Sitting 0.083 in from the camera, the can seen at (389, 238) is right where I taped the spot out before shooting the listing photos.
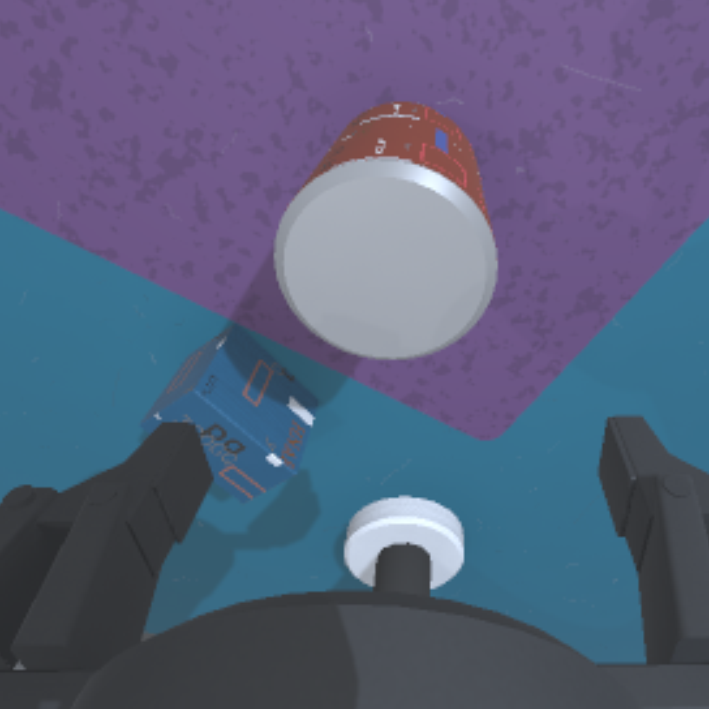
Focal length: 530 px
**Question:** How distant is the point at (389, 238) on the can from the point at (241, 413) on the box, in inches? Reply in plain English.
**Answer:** 6.3 in

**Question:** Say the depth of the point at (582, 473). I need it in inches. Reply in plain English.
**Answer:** I'd estimate 14.3 in.

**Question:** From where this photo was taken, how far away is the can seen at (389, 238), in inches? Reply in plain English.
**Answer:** 0.083 in can't be right. It looks like about 6.4 in.

